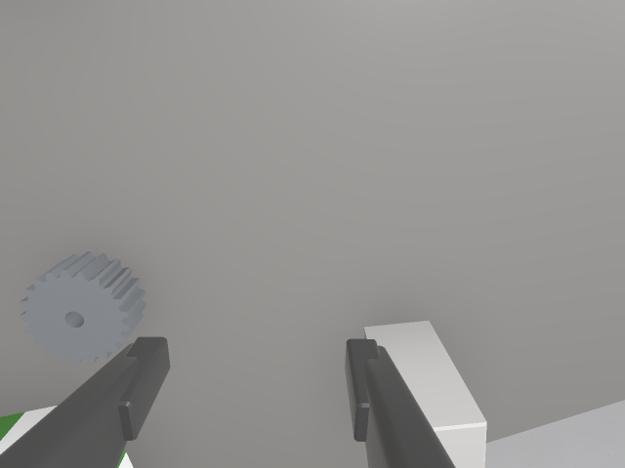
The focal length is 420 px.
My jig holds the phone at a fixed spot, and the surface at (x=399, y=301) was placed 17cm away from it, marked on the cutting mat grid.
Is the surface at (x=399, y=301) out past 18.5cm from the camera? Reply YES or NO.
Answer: NO
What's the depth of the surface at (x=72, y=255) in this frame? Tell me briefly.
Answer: Depth: 15.7cm.
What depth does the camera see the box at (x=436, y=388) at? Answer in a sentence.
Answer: The camera is 13.4cm from the box at (x=436, y=388).
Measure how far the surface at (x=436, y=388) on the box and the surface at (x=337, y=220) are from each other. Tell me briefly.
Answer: Straight line: 6.7cm.
